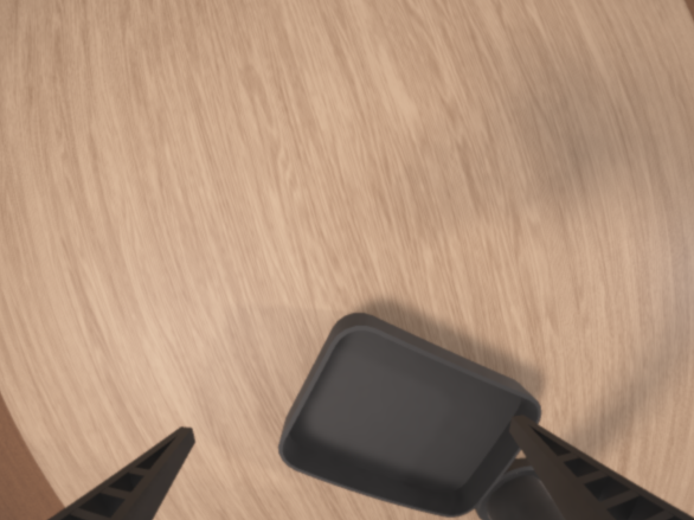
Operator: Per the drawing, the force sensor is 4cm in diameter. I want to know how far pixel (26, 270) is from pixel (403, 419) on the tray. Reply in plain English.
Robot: Straight line: 42.8cm.
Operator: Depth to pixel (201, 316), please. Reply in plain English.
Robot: I'd say 31.2cm.
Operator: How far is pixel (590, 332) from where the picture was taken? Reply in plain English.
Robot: Roughly 32.2cm from the viewpoint.
